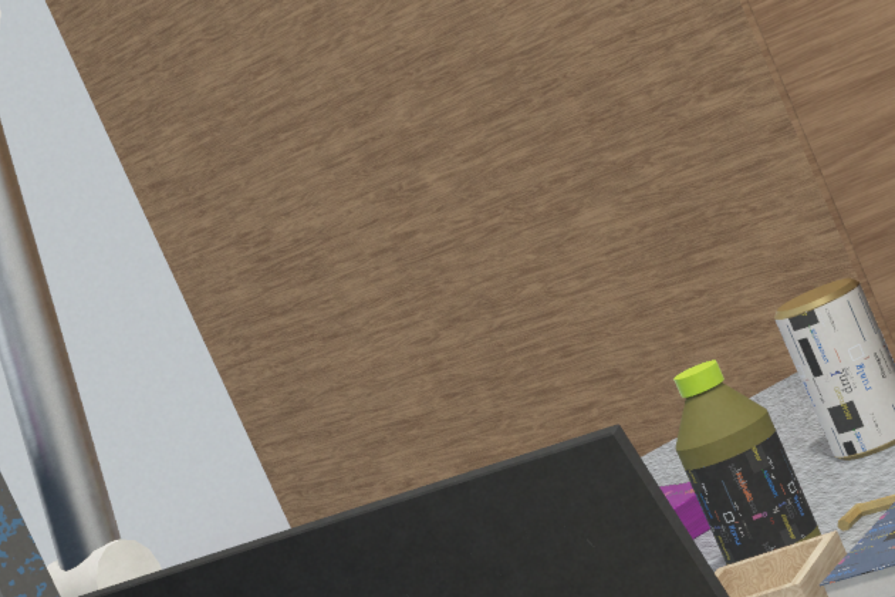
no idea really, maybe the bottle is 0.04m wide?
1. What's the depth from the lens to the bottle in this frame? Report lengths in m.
1.69m
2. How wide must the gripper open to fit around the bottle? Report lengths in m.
0.06m
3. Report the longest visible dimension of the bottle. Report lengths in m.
0.13m
